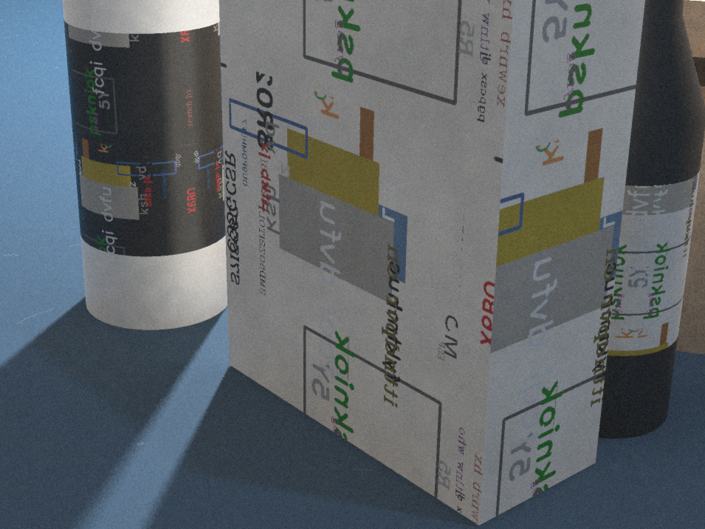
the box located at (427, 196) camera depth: 0.431 m
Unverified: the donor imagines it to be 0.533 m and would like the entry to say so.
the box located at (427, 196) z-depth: 0.431 m
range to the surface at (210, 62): 0.571 m
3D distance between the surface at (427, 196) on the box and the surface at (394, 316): 0.056 m
